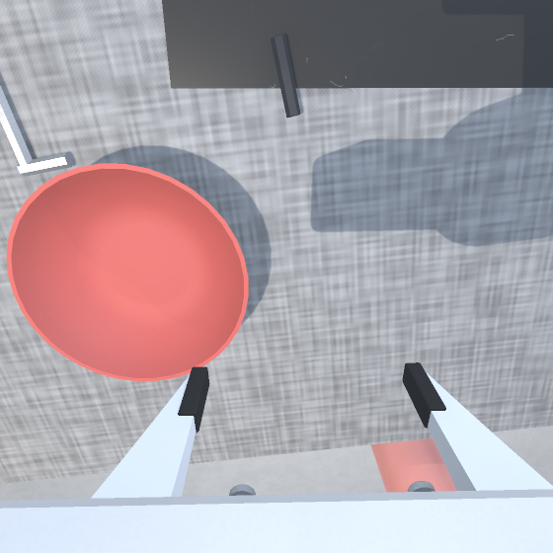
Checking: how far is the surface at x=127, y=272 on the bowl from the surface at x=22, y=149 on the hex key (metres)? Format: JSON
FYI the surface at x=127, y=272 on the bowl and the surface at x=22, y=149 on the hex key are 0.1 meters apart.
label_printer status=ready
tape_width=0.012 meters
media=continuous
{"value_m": 0.1}
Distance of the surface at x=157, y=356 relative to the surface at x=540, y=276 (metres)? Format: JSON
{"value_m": 0.3}
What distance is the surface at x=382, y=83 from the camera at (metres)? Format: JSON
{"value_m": 0.223}
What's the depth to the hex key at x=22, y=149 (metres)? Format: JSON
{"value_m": 0.228}
